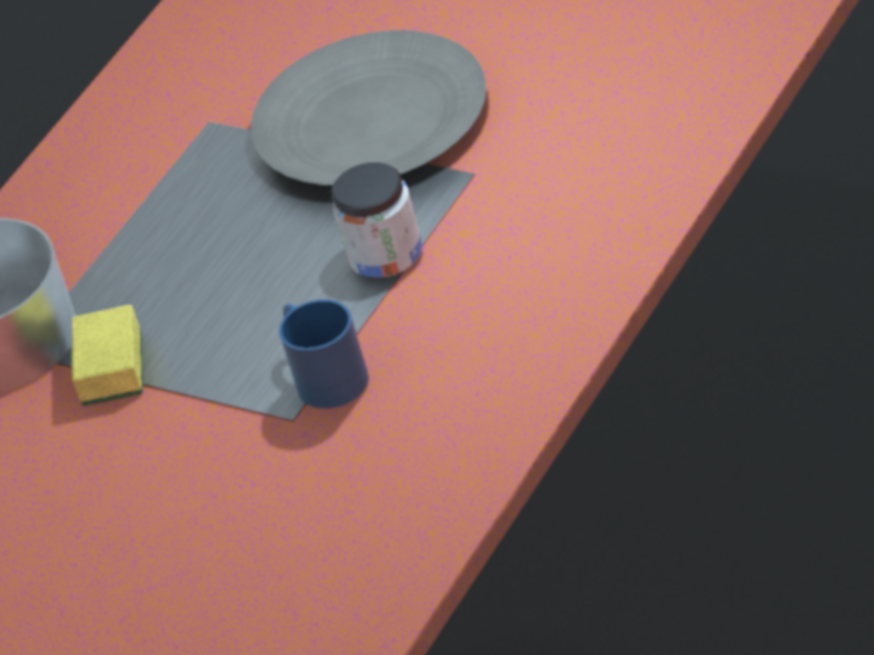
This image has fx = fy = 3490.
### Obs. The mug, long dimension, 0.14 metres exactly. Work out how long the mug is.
0.14 metres.

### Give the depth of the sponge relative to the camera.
The depth is 4.62 metres.

